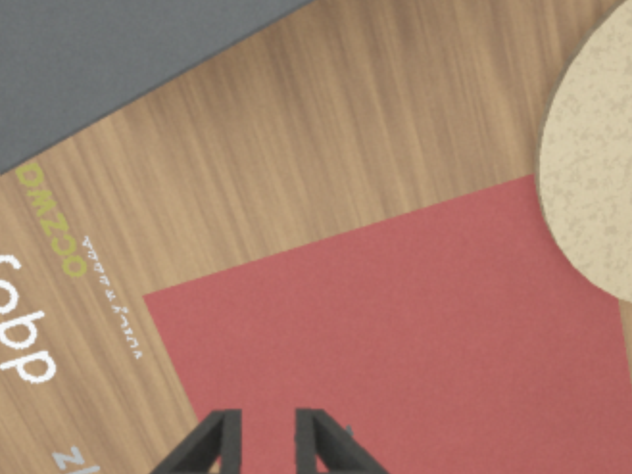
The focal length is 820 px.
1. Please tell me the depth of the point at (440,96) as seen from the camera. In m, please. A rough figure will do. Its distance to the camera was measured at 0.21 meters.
0.21 meters.
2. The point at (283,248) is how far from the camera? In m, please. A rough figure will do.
0.22 meters.
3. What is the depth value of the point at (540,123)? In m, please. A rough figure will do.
0.21 meters.
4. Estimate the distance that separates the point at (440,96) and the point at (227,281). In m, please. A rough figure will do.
0.08 meters.
